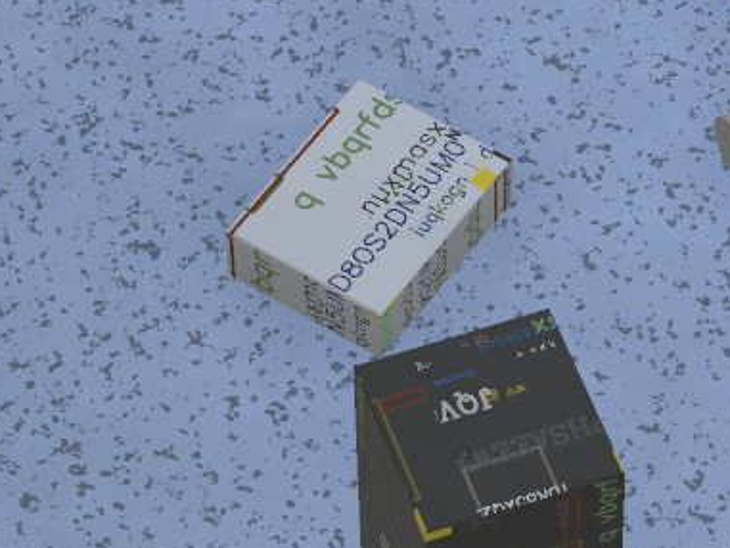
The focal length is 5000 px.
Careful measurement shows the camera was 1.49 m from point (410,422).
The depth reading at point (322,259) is 1.72 m.
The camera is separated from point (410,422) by 1.49 m.
